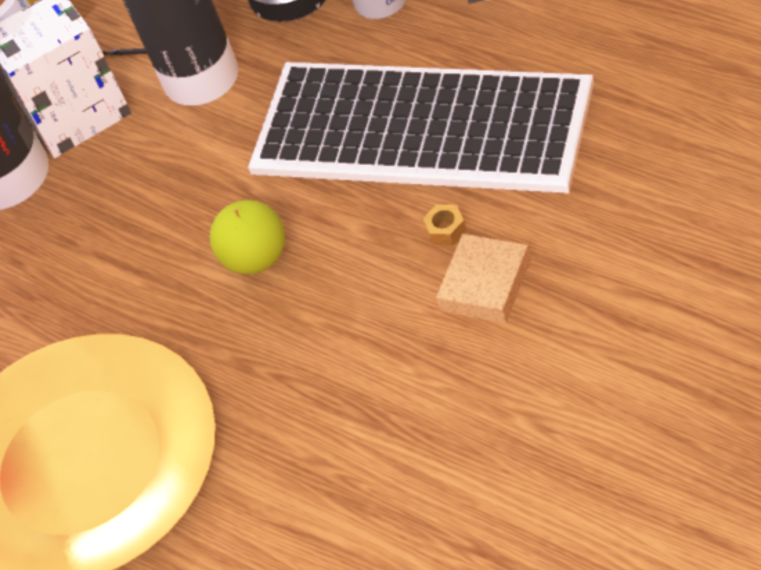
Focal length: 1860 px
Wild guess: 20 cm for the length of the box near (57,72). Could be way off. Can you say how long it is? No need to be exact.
About 14 cm.
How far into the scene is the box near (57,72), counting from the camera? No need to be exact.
Its depth is about 171 cm.
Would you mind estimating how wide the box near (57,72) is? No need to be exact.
I'd estimate 9 cm.
